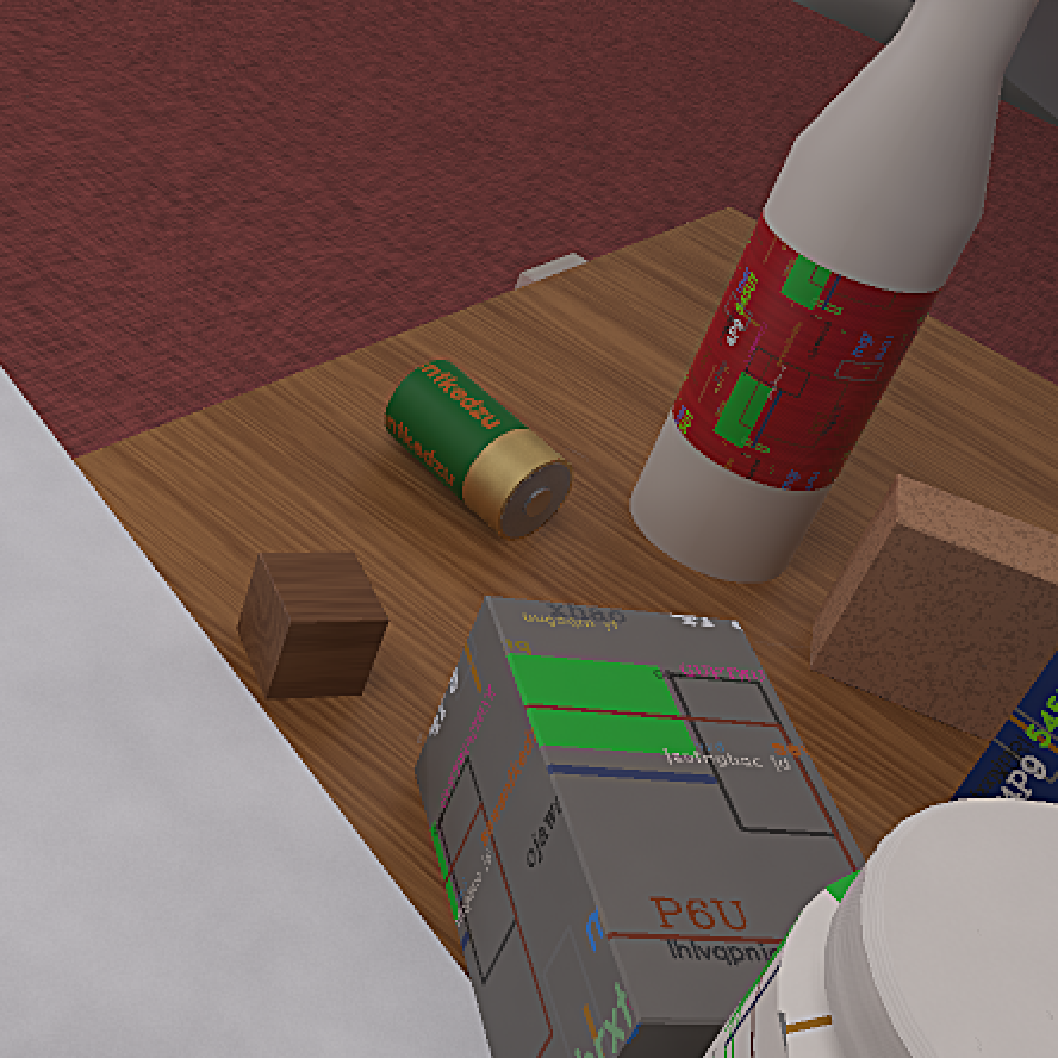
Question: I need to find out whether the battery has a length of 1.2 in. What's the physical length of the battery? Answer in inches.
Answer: 2.7 in.

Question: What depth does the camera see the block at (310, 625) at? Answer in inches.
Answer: 16.7 in.

